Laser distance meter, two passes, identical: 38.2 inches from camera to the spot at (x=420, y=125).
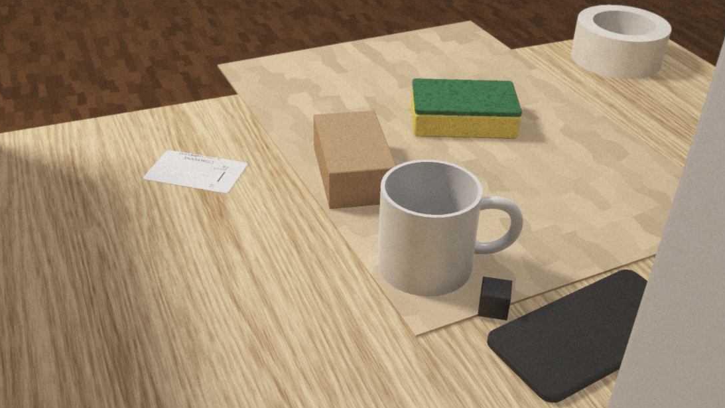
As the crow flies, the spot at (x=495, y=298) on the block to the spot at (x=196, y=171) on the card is 15.5 inches.
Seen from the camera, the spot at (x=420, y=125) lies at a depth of 38.2 inches.
